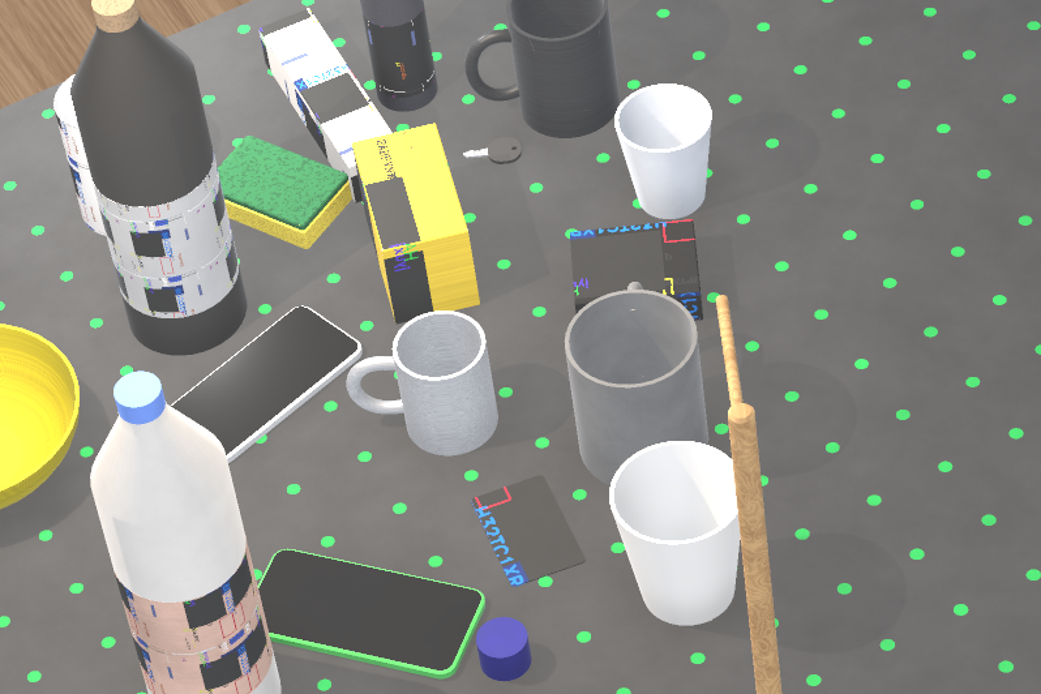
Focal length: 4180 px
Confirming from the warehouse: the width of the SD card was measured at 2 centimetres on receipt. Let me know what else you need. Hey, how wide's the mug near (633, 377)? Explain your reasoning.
Depth ≈ 282.5 cm
Edges: (572, 390), (701, 371)
Apparent size = √((701 − 572)² + (390 − 371)²) = 130 px
True size = depth × apparent size / focal length = 282.5 × 130 / 4180 = 8.8 cm
